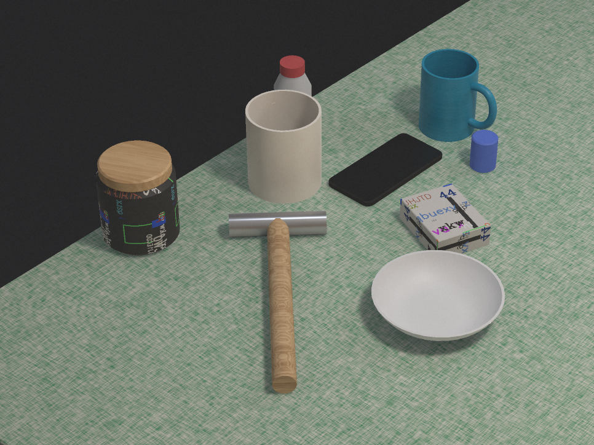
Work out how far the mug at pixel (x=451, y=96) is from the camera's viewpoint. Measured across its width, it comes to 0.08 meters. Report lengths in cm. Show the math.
True size ≈ 8.0 cm (as stated)
Edge pixels: (420, 95), (493, 95)
Size in the image = 493 - 420 = 73 px
Focal length ≈ 1480 px
Distance from the camera = focal length · true size / size in the image = 1480 · 8.0 / 73 = 162.2 cm
